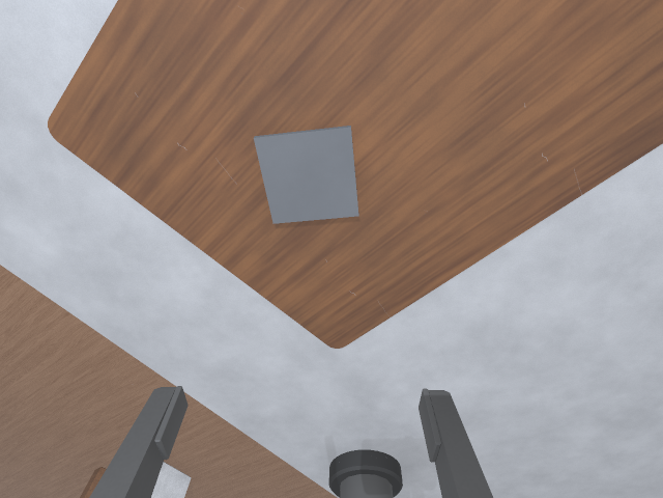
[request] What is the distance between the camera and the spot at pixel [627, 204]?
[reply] 263 mm
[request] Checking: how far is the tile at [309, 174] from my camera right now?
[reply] 253 mm
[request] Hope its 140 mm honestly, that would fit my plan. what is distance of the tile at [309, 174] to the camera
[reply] 253 mm
